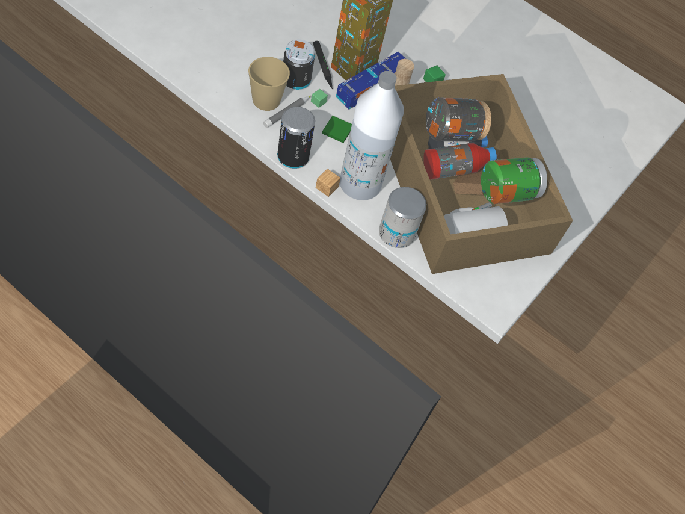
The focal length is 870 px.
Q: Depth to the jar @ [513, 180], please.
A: about 1.65 m
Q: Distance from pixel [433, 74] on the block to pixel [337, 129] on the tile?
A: about 0.27 m
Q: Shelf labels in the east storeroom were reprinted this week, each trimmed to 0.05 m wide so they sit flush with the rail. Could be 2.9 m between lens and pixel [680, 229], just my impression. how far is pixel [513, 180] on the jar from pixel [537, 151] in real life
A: about 0.12 m
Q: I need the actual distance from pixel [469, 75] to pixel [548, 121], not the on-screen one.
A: about 0.21 m
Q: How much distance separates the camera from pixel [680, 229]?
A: about 2.77 m
